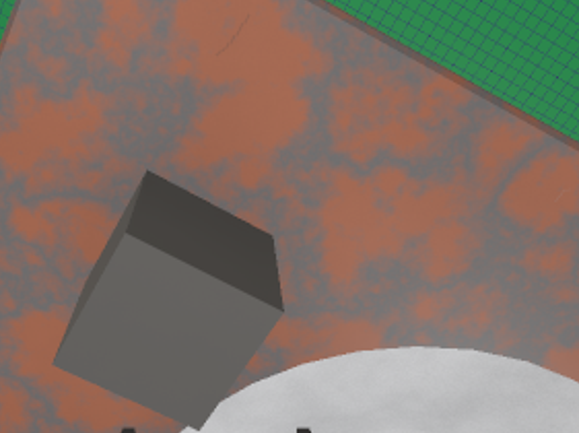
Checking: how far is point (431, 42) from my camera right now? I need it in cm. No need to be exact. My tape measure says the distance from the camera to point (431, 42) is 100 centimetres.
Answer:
100
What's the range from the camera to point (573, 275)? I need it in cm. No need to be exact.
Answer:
23
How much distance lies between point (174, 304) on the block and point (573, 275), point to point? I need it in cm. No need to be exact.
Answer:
14
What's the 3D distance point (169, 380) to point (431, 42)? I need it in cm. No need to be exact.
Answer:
91
